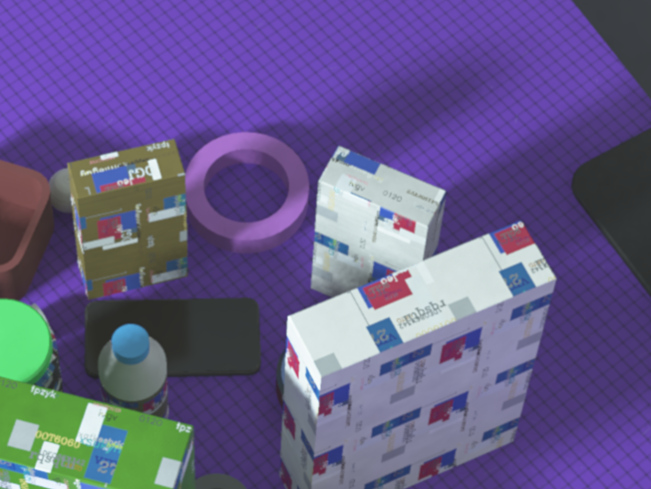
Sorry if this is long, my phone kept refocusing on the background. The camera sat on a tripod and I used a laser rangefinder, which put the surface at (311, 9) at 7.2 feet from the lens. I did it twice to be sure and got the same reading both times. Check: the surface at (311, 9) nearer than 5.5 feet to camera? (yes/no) No.
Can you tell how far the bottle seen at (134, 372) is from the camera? Around 6.2 feet.
